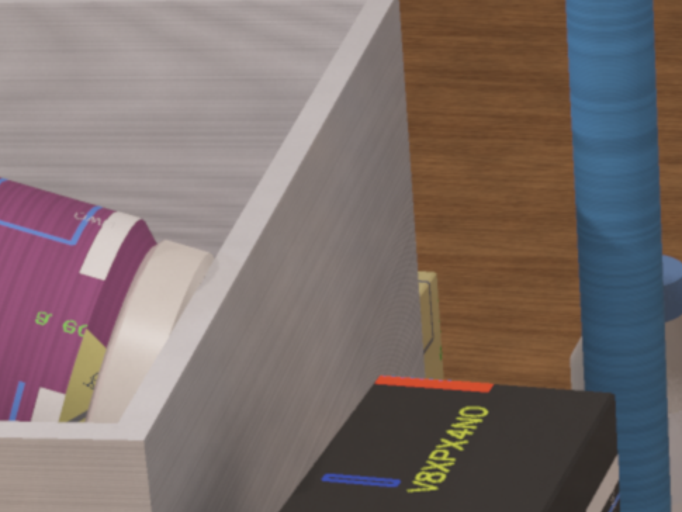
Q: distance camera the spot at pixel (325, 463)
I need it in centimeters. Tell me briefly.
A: In camera coordinates, the spot at pixel (325, 463) has a depth of 68.8 cm.
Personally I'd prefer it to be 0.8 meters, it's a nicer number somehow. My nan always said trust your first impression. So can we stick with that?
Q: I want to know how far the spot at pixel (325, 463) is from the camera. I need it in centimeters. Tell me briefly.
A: The spot at pixel (325, 463) is at a depth of 68.8 cm.
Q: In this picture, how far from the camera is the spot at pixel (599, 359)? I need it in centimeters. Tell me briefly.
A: Seen from the camera, the spot at pixel (599, 359) lies at a depth of 88.6 cm.
